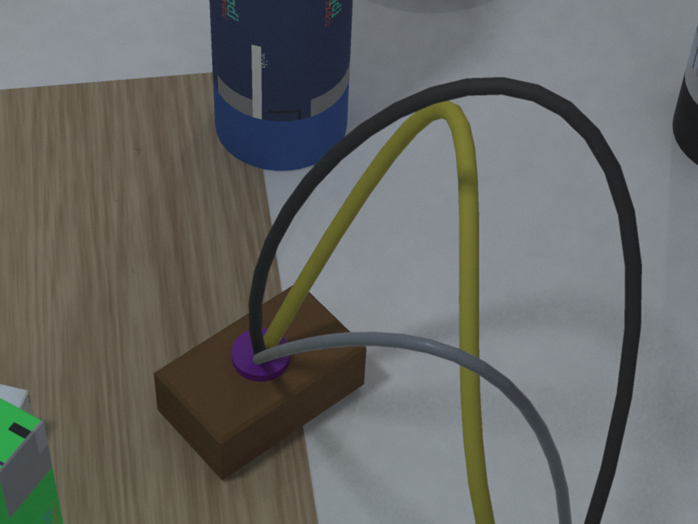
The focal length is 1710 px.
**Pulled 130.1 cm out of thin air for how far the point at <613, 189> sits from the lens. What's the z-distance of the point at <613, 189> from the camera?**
60.5 cm

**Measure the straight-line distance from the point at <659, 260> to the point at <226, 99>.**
25.1 cm

